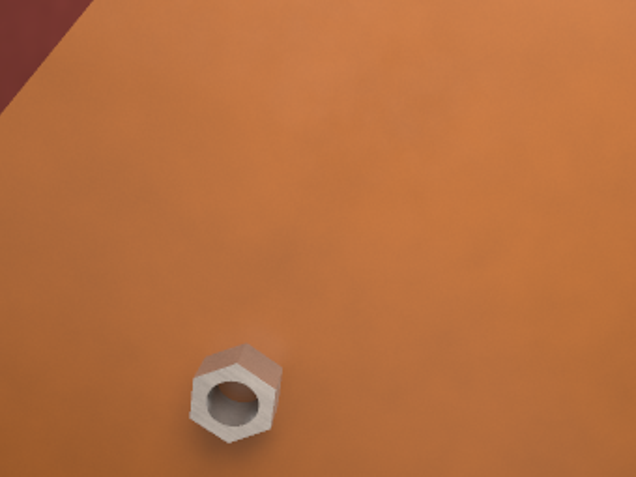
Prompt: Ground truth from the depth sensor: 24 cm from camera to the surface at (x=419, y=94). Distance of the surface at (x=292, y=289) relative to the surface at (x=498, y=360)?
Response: 9.4 cm.

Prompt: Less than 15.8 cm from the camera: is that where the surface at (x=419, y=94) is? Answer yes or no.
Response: No.

